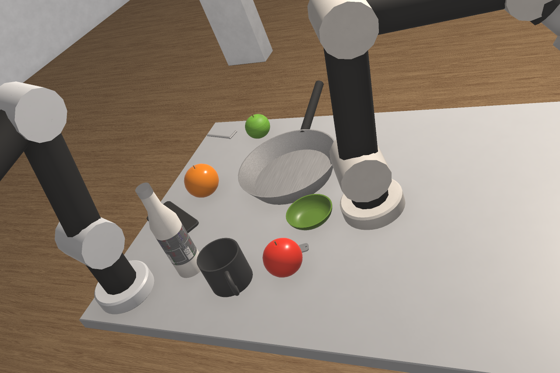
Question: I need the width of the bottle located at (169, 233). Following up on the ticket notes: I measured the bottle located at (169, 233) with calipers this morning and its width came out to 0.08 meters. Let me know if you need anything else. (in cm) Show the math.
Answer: Real size = 8.0 cm (your figure)
No estimate is needed, so the answer is 8.0 cm.
